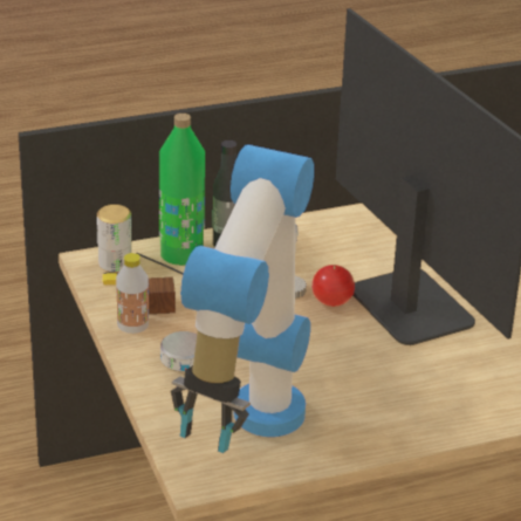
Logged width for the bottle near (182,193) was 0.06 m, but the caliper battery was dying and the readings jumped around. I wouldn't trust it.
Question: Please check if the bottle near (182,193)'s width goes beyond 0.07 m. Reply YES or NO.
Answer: YES.

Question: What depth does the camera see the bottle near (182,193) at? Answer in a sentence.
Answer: Measured from the camera, the bottle near (182,193) is 2.99 m away.

